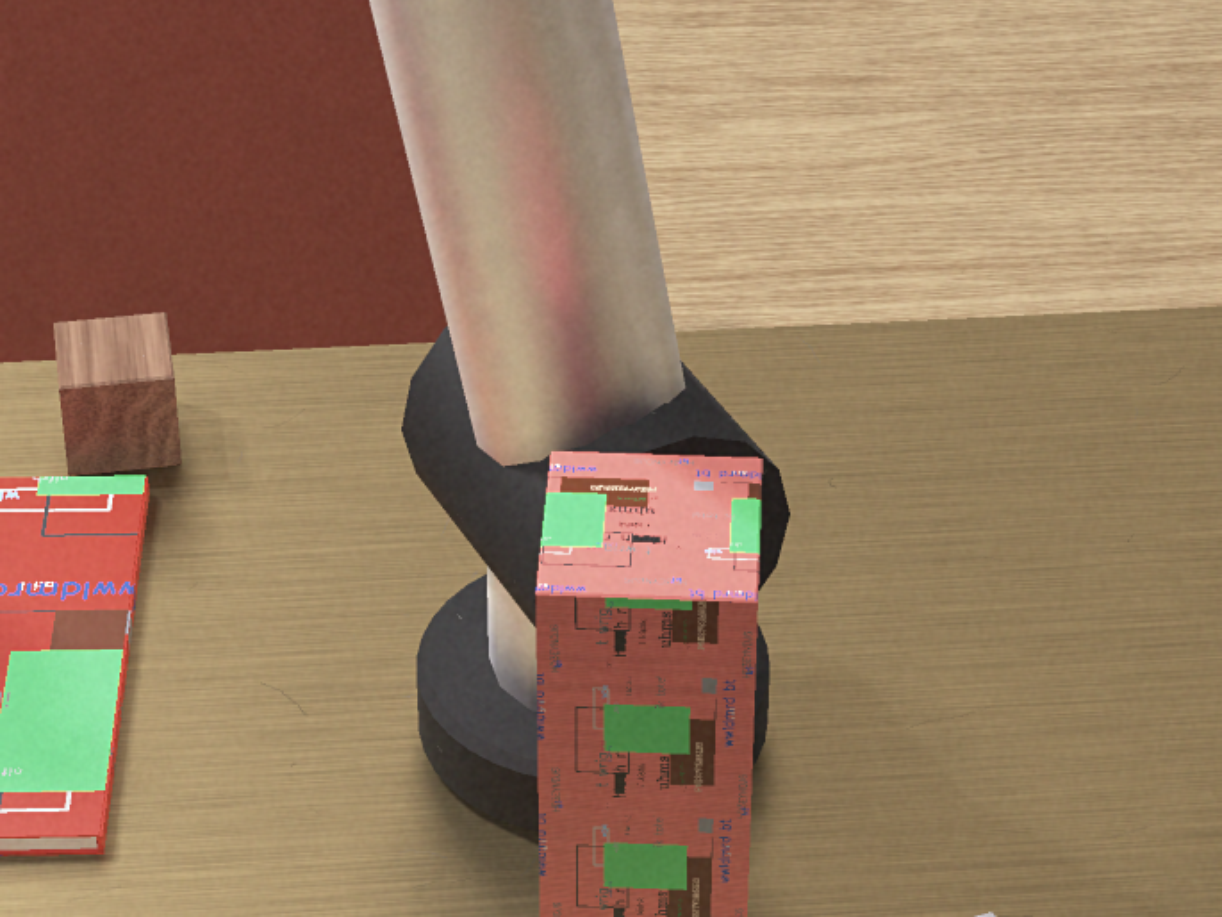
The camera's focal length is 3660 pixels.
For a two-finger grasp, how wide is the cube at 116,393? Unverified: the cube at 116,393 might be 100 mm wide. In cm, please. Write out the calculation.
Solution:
Depth ≈ 148.1 cm
Endpoints: (61, 399), (173, 388)
Size in the image = √((173 − 61)² + (399 − 388)²) = 113 px
True size = depth × size in the image ÷ focal length = 148.1 × 113 ÷ 3660 = 4.6 cm
